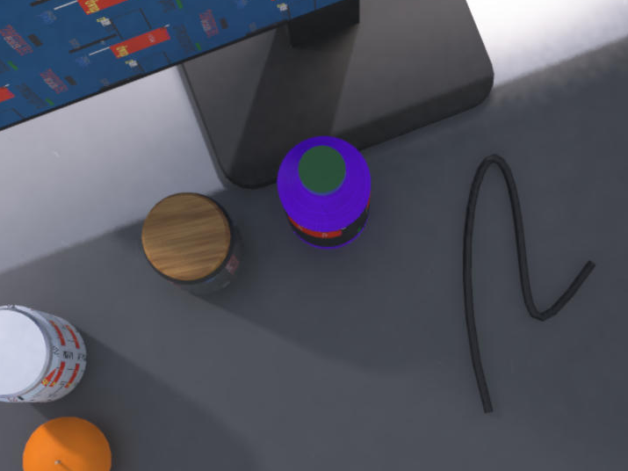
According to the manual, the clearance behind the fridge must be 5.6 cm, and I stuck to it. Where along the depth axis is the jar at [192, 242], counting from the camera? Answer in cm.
99.7 cm
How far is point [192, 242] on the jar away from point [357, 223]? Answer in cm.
11.6 cm
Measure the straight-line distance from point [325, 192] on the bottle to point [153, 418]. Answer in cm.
26.8 cm
